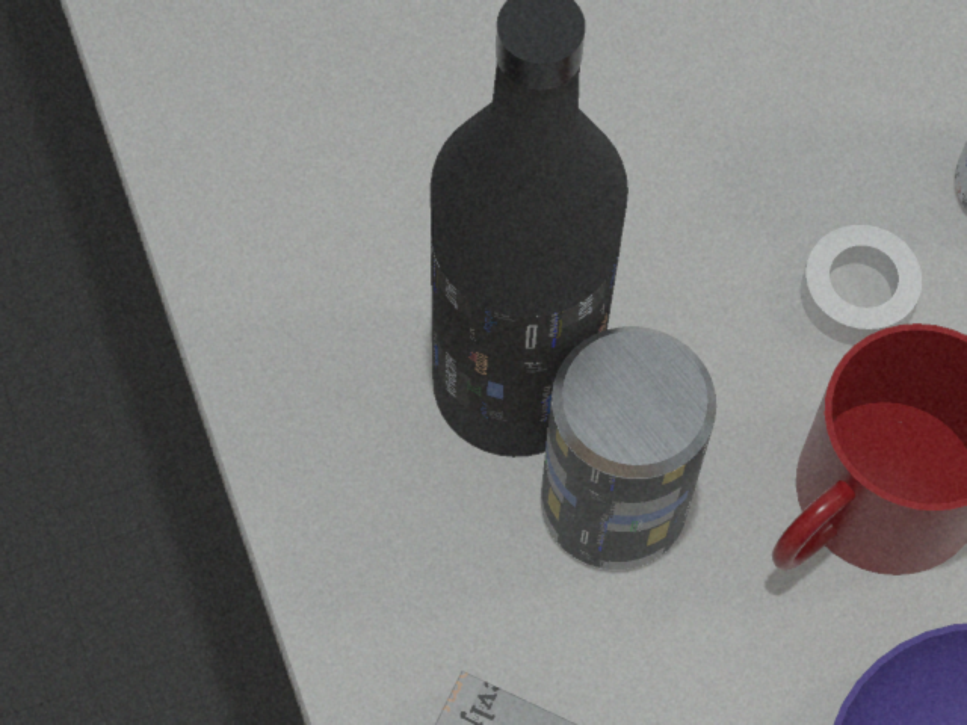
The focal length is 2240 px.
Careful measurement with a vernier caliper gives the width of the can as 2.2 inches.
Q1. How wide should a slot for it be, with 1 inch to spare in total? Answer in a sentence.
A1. It works out to 3.2 inches.

